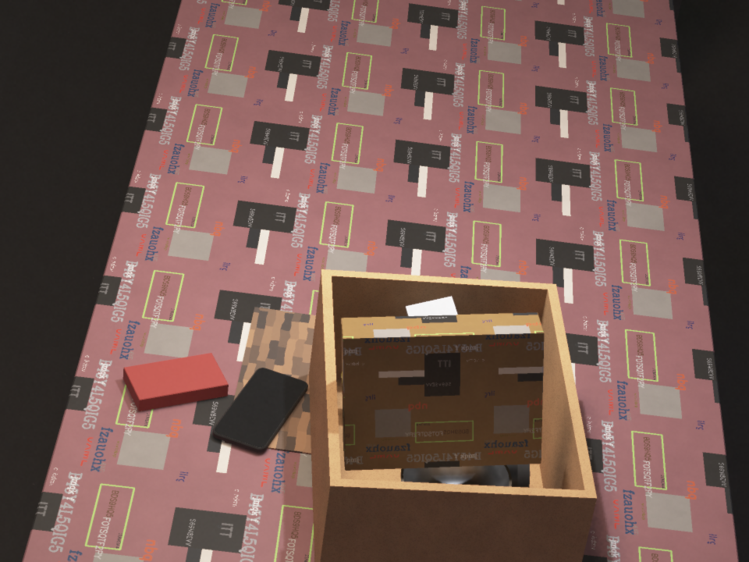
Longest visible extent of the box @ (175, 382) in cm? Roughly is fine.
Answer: 12 cm
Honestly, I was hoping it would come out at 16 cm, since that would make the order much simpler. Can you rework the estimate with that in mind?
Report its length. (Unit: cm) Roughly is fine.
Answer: 12 cm
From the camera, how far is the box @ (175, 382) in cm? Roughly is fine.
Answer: 260 cm
